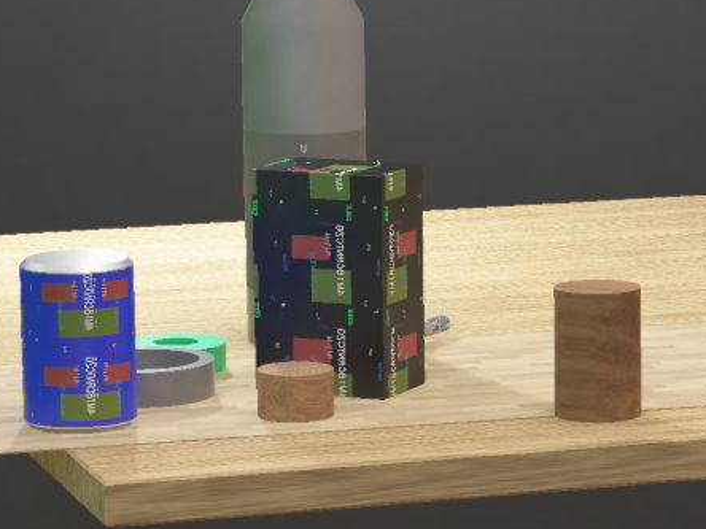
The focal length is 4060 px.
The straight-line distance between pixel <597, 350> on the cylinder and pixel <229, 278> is 0.7m.
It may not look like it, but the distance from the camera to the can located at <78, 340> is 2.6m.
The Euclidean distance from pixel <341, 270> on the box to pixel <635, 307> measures 0.2m.
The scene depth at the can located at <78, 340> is 2.6m.
